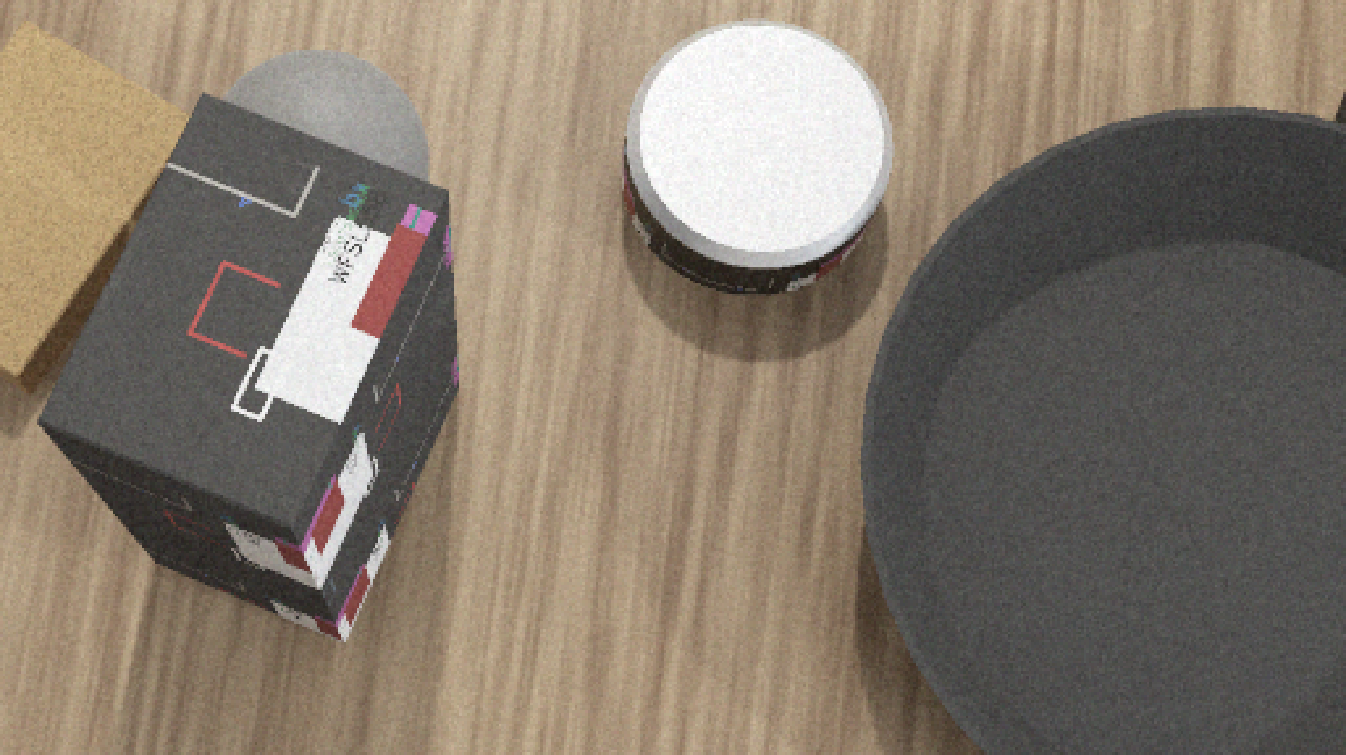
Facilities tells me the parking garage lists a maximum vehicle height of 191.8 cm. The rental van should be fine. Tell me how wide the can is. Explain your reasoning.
Depth ≈ 62.1 cm
Endpoints: (623, 158), (890, 158)
Apparent size = 890 − 623 = 267 px
Focal length ≈ 1970 px
Physical size = depth × apparent size ÷ focal length = 62.1 × 267 ÷ 1970 = 8.4 cm
